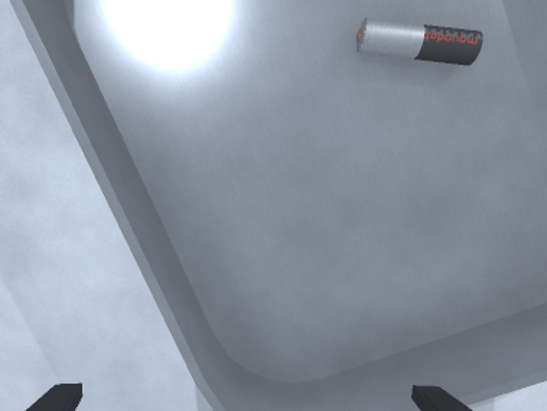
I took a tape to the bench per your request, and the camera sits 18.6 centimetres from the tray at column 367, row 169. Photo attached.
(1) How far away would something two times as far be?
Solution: 37.2 centimetres
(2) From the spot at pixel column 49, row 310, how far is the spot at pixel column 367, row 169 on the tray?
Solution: 16.2 centimetres
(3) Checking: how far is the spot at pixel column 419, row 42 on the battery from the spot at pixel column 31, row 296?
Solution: 20.1 centimetres
